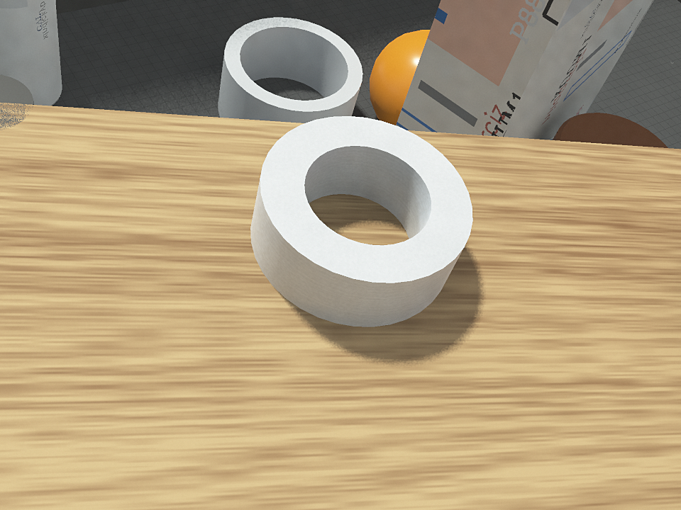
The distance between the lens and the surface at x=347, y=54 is 0.589m.
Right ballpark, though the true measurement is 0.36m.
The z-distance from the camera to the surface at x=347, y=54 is 0.36m.
